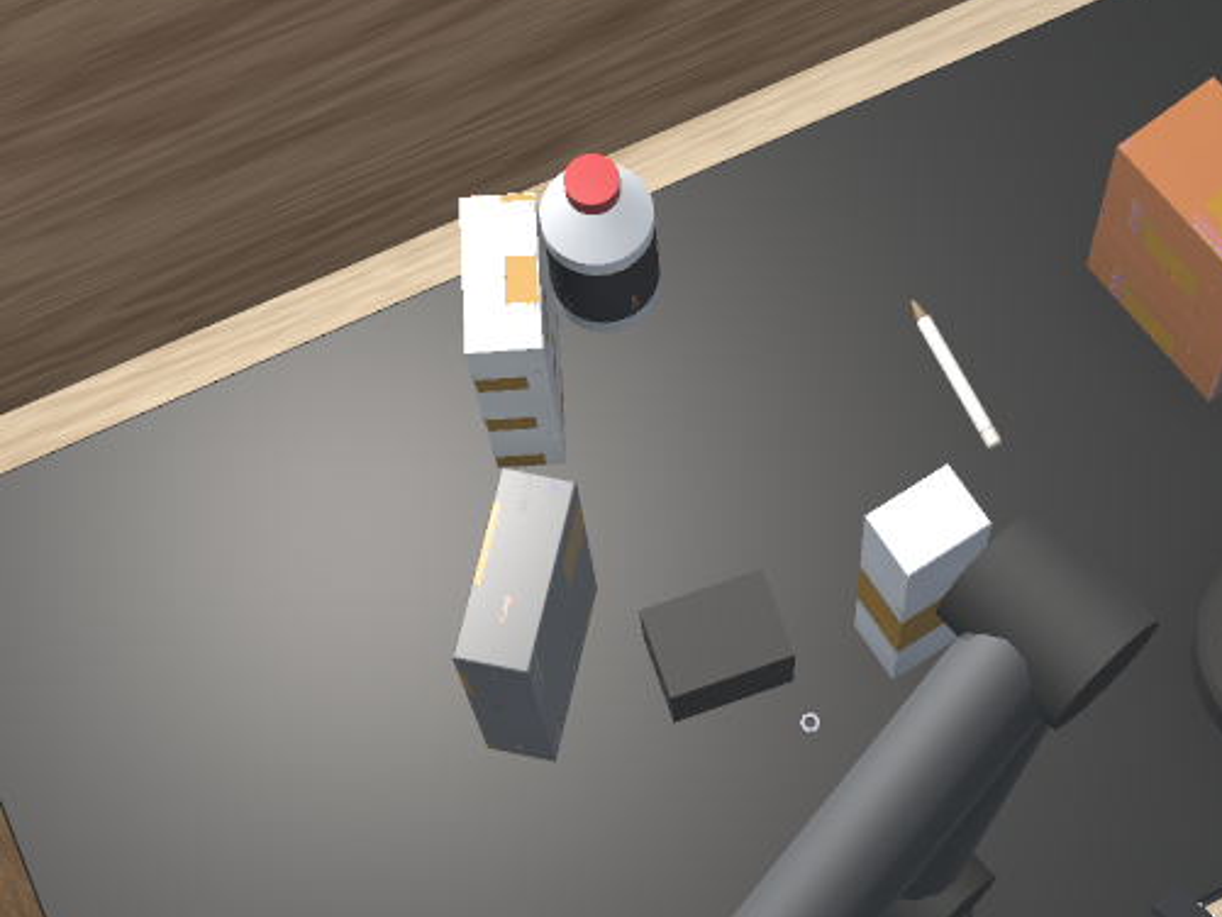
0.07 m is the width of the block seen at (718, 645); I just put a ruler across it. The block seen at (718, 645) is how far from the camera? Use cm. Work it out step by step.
Actual size: about 7.0 cm (given)
Opposite edges: (653, 667), (782, 622)
Size in pixels = sqrt((782 - 653)^2 + (667 - 622)^2) = 137 px
Focal length: about 2730 px
Depth = focal length * actual size / size in pixels = 2730 * 7.0 / 137 = 139.5 cm
